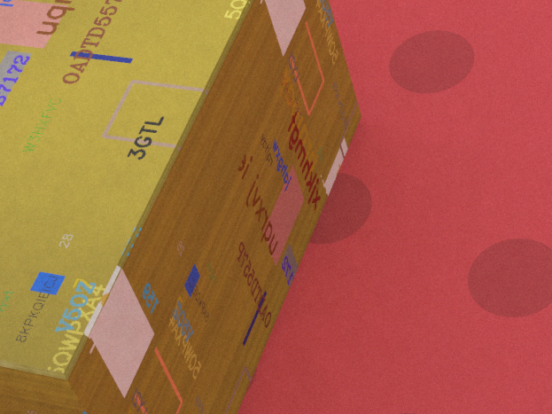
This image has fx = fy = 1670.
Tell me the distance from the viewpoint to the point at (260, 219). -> The point at (260, 219) sits about 0.369 meters away.
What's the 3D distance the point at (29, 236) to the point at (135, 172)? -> About 0.024 meters.
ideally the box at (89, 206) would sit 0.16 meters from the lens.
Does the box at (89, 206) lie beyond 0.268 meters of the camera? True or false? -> true
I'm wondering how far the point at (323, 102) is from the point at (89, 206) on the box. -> Looks like 0.09 meters.
